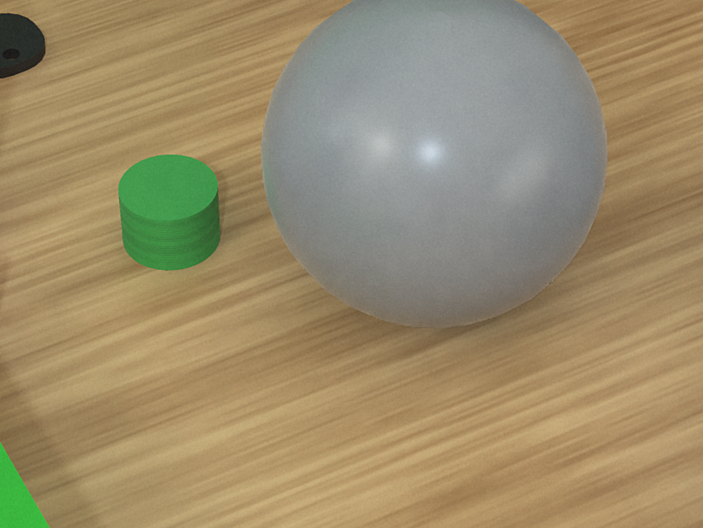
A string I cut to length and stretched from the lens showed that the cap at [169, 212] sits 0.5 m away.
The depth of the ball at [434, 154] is 0.449 m.
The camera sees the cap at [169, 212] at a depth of 0.5 m.
